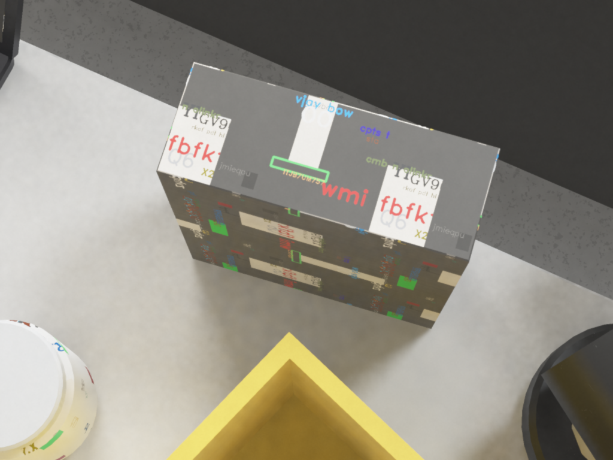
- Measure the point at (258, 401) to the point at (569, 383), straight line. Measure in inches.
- about 6.8 inches
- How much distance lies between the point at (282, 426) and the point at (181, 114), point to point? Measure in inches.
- about 10.1 inches
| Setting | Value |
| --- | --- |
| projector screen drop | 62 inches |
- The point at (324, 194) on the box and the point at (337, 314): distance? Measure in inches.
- about 8.3 inches
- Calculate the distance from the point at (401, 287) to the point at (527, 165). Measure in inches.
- about 30.9 inches
